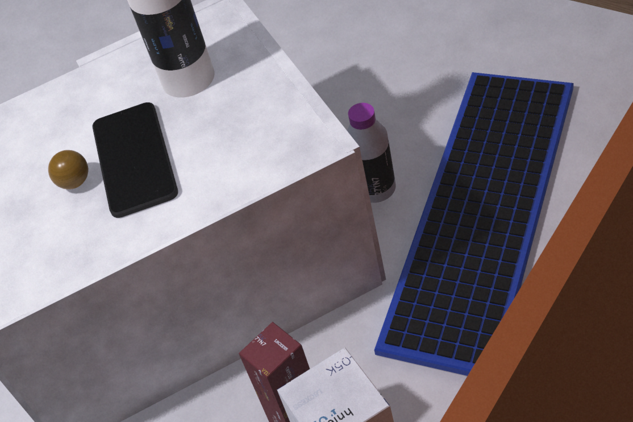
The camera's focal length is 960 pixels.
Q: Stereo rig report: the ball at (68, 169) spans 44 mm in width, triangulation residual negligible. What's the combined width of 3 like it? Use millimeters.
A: 132 mm
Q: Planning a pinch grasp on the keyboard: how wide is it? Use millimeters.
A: 151 mm
